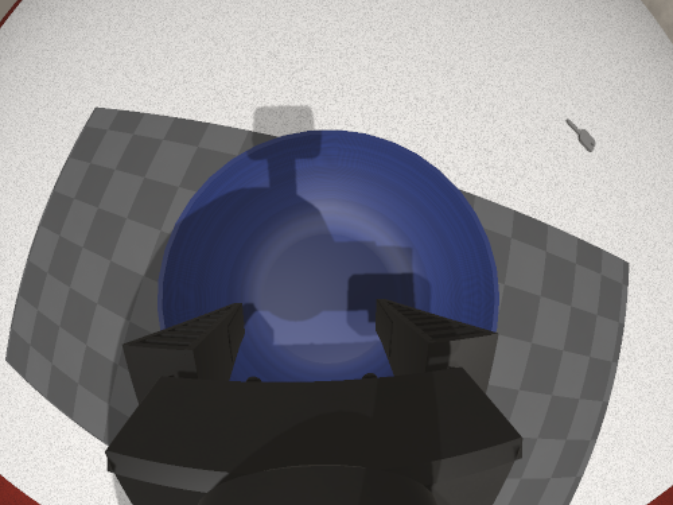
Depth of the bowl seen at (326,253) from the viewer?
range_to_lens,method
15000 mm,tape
That 15000 mm doesn't fit this picture. I'd estimate 187 mm.
